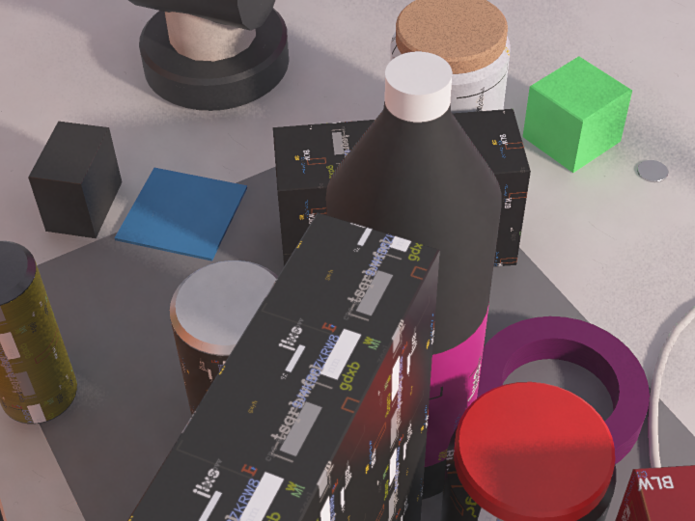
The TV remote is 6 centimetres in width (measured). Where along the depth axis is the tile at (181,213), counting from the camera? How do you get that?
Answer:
Physical size ≈ 8.1 cm
Opposite edges: (134, 203), (230, 223)
Size in pixels = √((230 − 134)² + (223 − 203)²) = 98 px
Focal length ≈ 1130 px
Depth = focal length × physical size ÷ size in pixels = 1130 × 8.1 ÷ 98 = 93.4 cm
